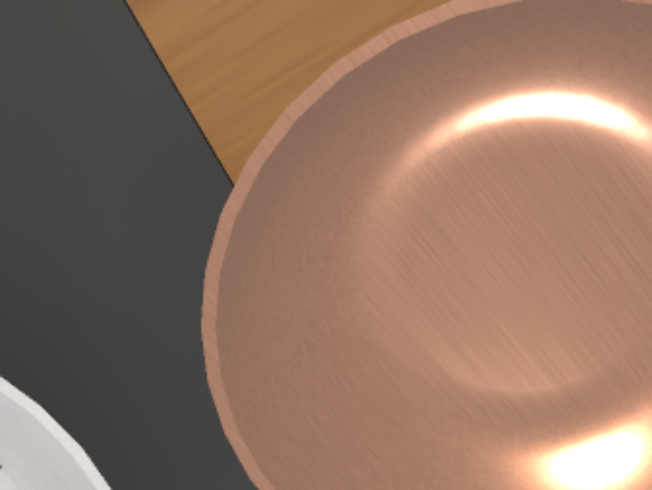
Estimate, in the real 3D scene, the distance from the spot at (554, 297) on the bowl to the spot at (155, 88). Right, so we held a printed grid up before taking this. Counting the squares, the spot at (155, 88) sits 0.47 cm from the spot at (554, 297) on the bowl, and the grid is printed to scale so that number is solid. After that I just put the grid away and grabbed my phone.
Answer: That 0.47 cm doesn't fit this picture. I'd estimate 10.7 cm.
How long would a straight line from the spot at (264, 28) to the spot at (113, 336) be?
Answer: approx. 8.7 cm
